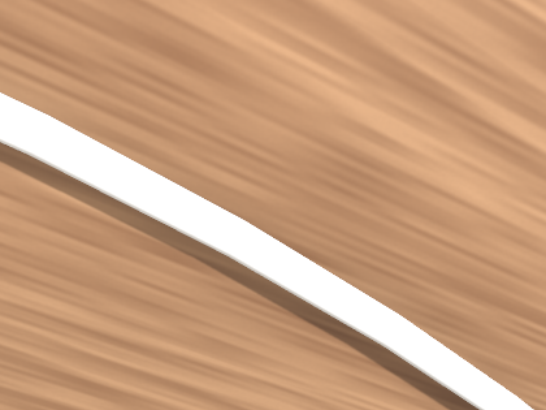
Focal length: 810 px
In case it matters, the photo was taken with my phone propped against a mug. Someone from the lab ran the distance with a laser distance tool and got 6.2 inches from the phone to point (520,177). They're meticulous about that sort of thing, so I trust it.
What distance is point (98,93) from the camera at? 5.5 inches
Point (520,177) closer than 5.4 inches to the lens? no
